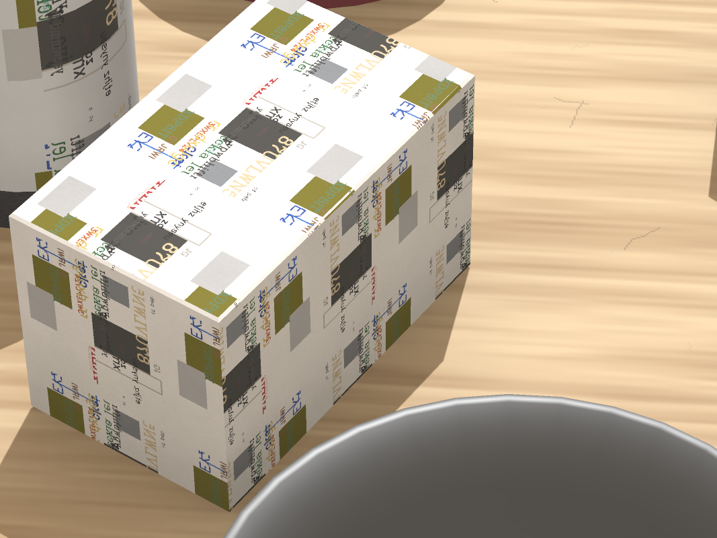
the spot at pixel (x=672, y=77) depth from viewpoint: 94.8 cm.
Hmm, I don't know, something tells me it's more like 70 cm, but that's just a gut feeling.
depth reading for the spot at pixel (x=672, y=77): 94.8 cm.
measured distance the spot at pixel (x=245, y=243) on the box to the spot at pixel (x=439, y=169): 7.7 cm.
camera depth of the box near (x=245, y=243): 78.9 cm.
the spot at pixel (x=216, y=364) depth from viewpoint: 78.1 cm.
